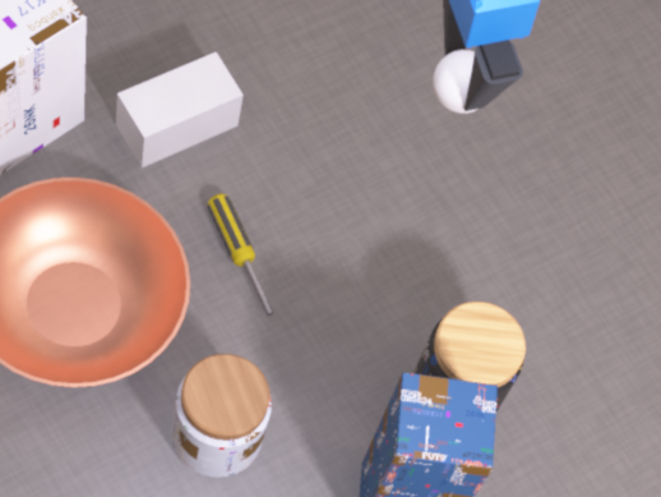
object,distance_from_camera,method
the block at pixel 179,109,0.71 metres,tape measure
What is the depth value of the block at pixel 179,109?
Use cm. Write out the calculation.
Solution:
Depth = 71.0 cm (as stated)
No estimate is needed, so the answer is 71.0 cm.
